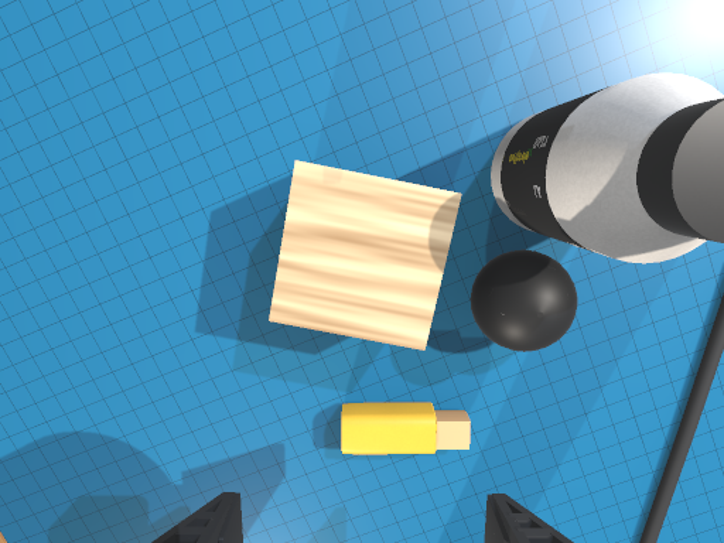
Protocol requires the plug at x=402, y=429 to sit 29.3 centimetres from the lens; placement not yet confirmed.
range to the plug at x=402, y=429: 20.2 centimetres
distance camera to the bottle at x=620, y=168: 11.3 centimetres
